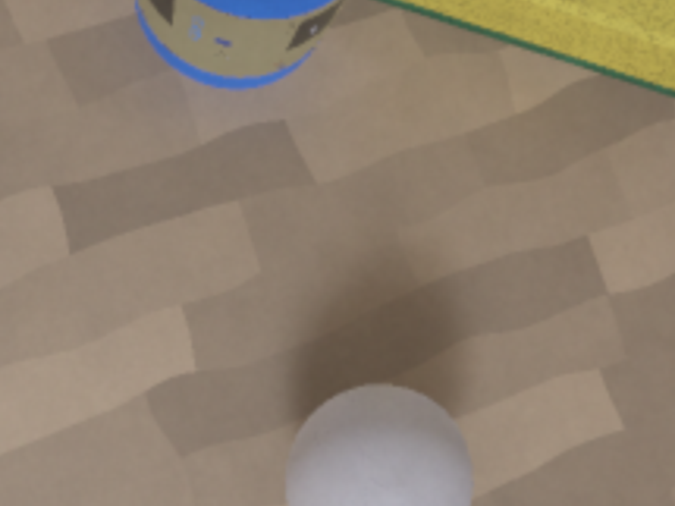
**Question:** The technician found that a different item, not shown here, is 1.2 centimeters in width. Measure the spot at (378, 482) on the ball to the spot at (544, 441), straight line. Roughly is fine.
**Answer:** About 7 centimeters

